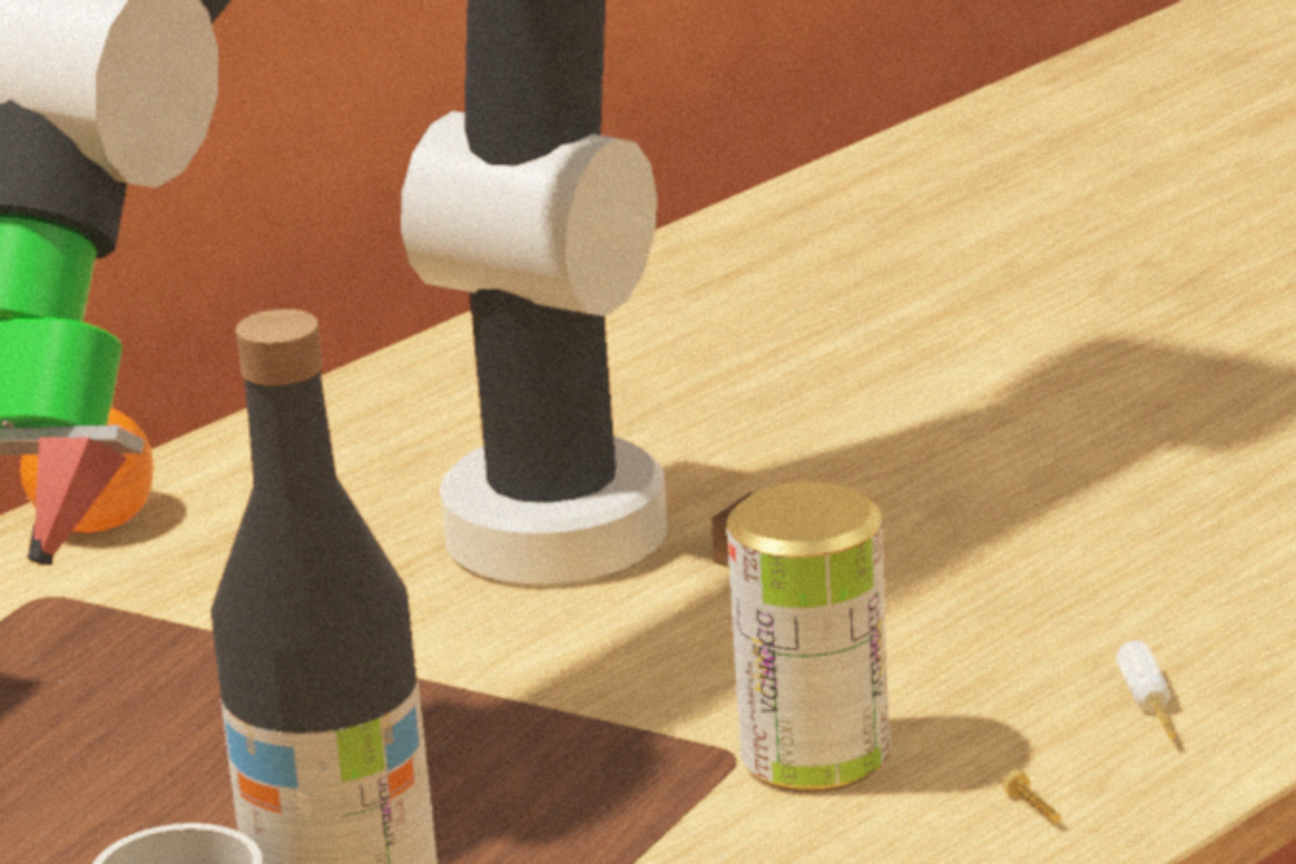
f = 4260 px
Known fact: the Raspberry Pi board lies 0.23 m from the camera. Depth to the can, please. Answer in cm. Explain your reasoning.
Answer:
True span ≈ 13.4 cm
Edge pixels: (801, 482), (819, 791)
Span in pixels = sqrt((819 - 801)^2 + (791 - 482)^2) = 310 px
Distance = focal length * true span / span in pixels = 4260 * 13.4 / 310 = 184.1 cm
